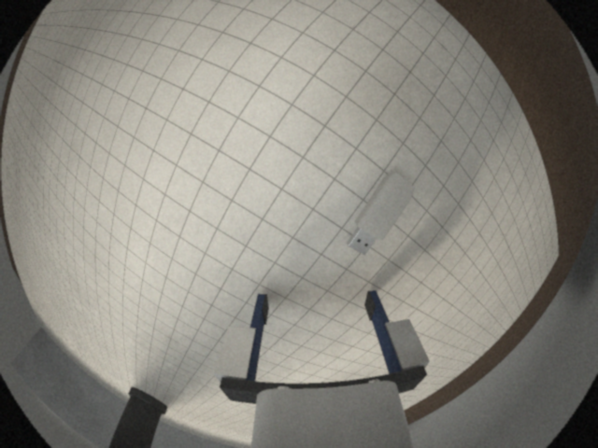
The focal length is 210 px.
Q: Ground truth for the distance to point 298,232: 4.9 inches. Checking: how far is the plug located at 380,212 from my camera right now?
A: In camera coordinates, the plug located at 380,212 has a depth of 4.3 inches.
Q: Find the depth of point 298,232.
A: Point 298,232 sits 4.9 inches from the camera.
